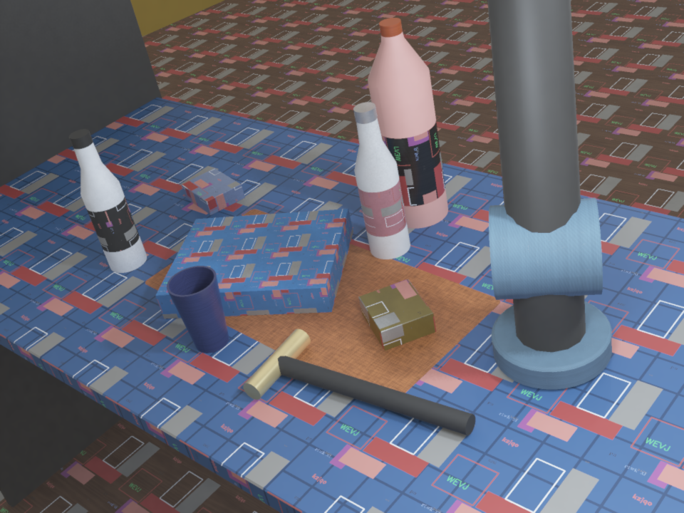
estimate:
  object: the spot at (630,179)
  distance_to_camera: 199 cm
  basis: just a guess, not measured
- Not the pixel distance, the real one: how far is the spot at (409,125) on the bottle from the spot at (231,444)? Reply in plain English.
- 50.8 cm or so.
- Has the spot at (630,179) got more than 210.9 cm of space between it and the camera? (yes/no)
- Yes.
